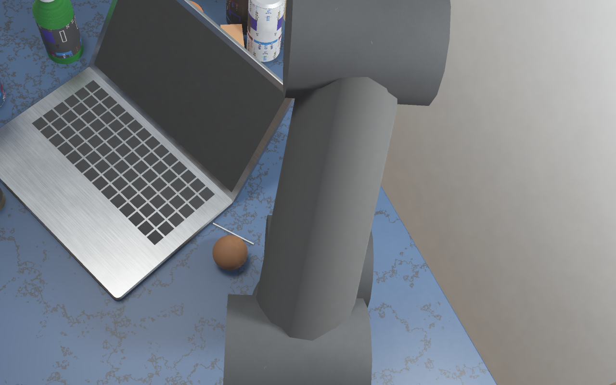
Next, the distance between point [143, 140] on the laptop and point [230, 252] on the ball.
around 22.7 cm
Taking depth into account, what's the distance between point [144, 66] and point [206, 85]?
around 11.2 cm
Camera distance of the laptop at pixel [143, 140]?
around 104.8 cm
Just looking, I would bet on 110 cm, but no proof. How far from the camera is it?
around 104.8 cm
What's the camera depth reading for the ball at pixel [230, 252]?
around 95.1 cm
